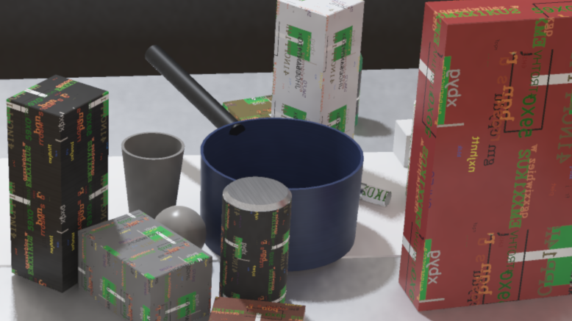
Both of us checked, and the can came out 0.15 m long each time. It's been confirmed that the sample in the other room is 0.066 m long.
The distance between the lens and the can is 1.92 m.
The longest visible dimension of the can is 0.15 m.
